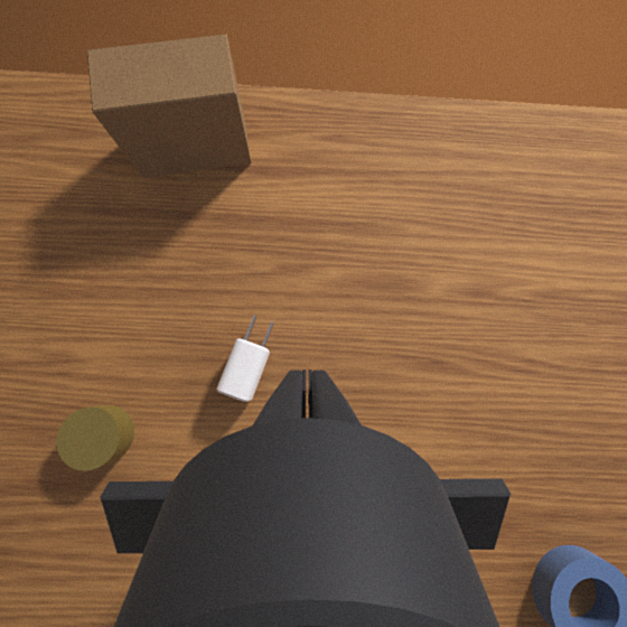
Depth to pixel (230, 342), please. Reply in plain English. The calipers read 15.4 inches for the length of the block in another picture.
10.7 inches from the camera.
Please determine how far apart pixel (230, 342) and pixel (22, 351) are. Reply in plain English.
Around 5.7 inches, point to point.
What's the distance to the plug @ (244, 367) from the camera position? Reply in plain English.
9.5 inches.
